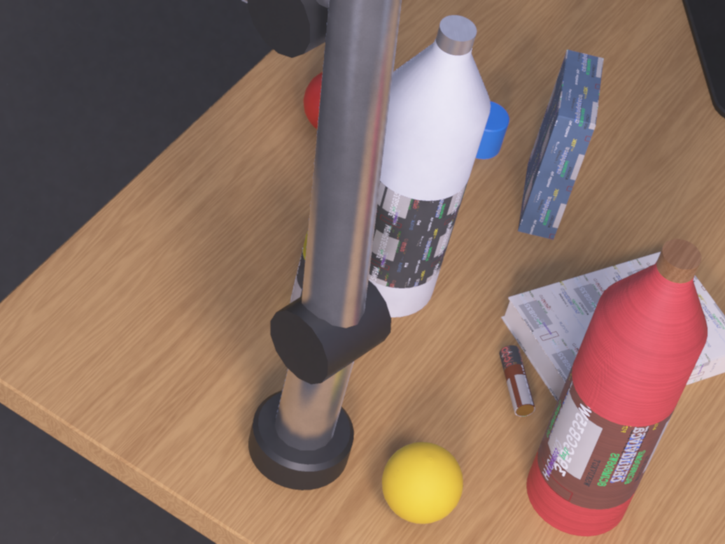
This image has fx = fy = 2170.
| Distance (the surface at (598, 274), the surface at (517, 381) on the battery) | 15 centimetres |
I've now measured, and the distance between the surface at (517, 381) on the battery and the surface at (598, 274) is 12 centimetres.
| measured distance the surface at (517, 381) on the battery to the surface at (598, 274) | 12 centimetres |
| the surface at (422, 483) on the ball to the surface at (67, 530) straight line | 65 centimetres |
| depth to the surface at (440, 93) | 141 centimetres |
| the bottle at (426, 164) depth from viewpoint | 144 centimetres |
